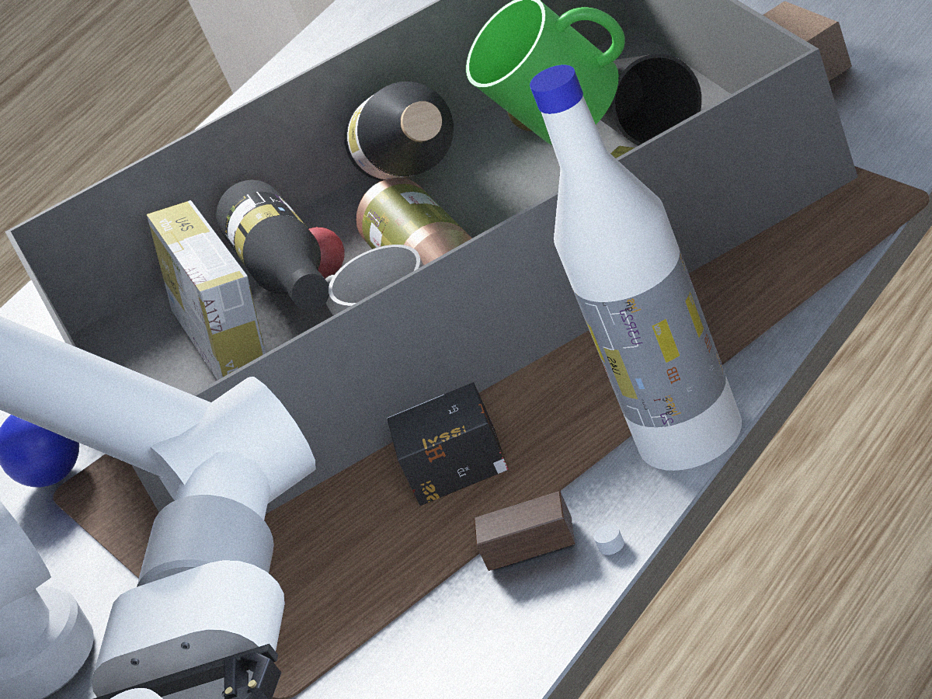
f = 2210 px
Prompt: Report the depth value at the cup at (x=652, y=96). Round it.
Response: Its depth is about 1.9 m.

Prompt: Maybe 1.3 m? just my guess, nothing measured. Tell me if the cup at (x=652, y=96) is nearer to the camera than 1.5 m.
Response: no

